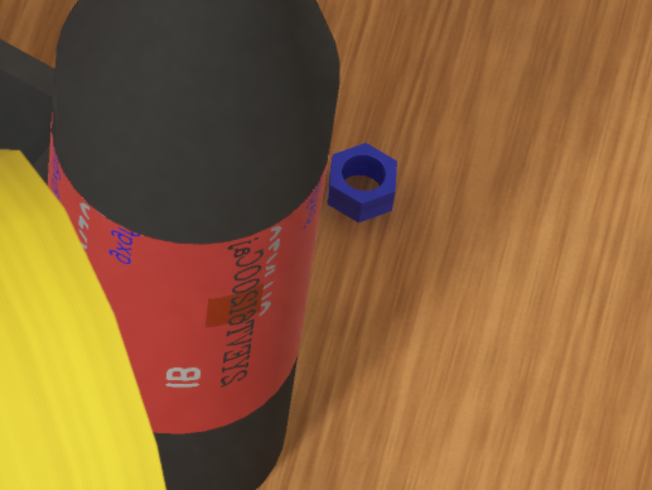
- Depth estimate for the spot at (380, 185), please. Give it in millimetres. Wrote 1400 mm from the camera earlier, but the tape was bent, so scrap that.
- about 1050 mm
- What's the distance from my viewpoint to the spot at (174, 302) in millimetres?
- about 913 mm
